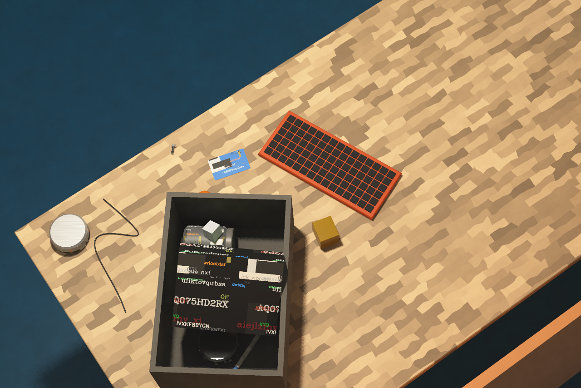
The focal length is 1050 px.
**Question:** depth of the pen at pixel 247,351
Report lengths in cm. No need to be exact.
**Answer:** About 222cm

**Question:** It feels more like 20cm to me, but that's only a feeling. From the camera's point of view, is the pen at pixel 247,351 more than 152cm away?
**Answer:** Yes

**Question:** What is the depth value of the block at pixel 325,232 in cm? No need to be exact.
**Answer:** About 228cm

